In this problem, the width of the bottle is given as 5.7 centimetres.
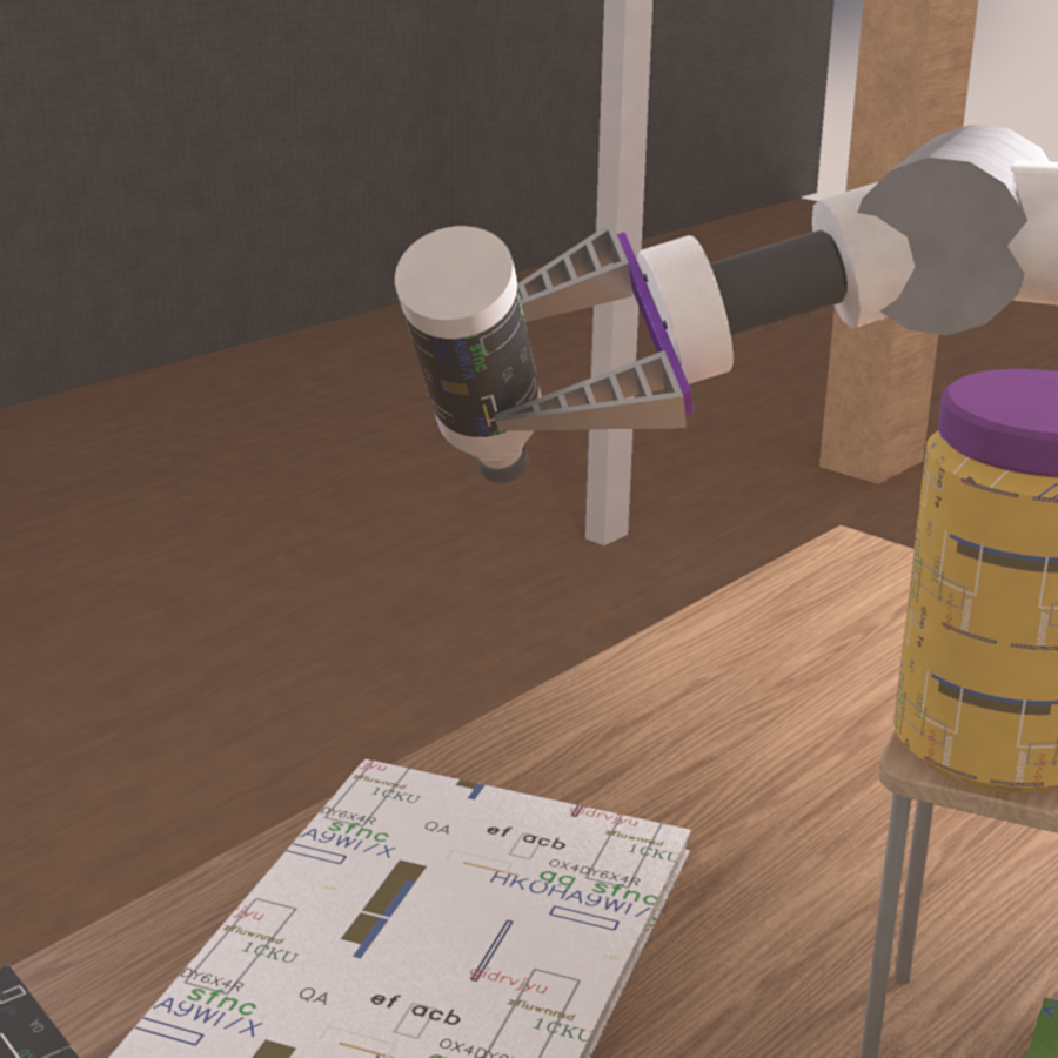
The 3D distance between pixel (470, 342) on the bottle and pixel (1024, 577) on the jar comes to 36.7 centimetres.
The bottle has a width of 5.7 centimetres.
